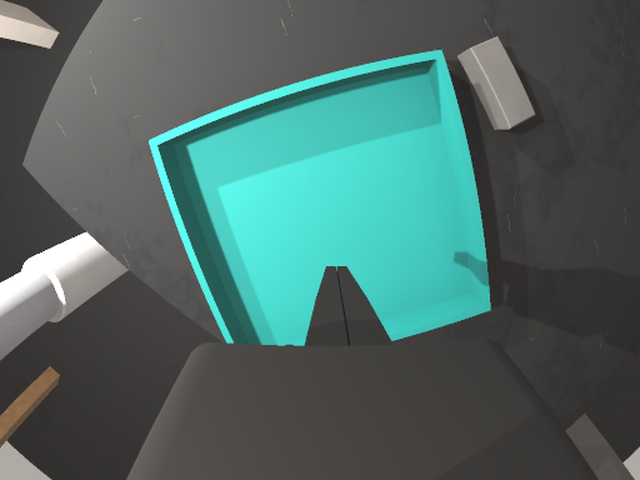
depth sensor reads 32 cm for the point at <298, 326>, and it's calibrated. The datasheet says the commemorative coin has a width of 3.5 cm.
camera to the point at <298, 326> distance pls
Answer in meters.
0.32m
